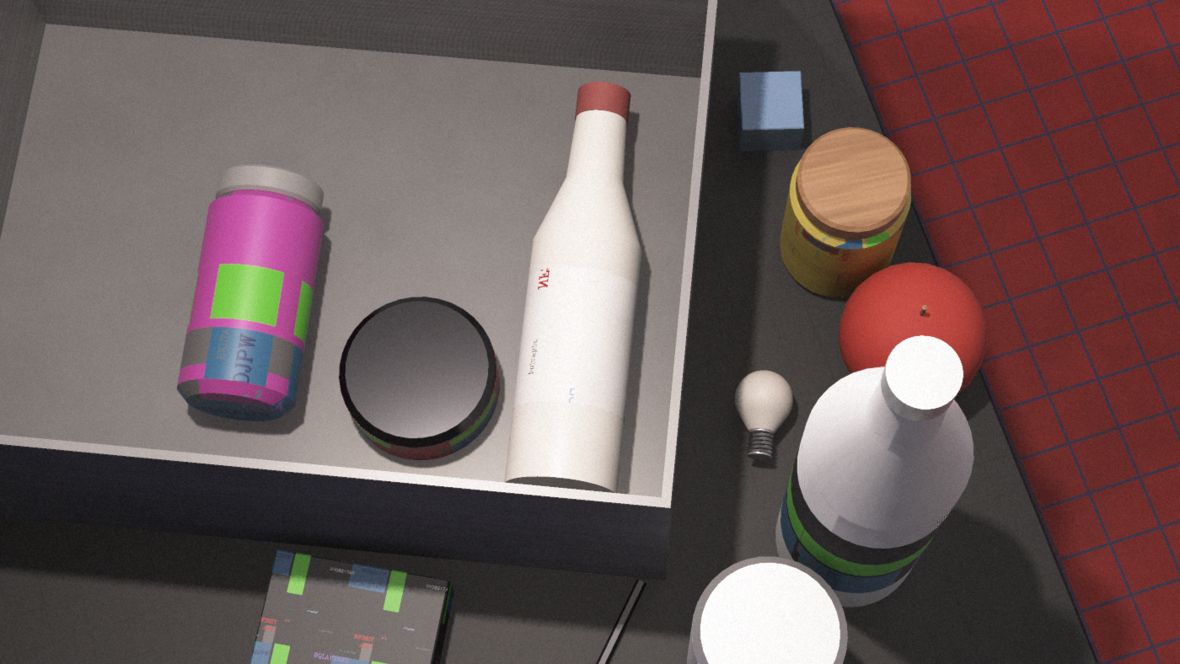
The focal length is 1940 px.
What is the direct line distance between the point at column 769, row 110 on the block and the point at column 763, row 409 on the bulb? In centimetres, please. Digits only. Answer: 17.5
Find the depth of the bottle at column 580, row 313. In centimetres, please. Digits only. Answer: 101.8
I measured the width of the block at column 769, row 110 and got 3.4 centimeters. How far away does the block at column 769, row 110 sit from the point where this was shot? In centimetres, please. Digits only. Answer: 101.5
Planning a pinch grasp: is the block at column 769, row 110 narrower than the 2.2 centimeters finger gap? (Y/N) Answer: N
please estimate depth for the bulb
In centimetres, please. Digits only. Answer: 96.5
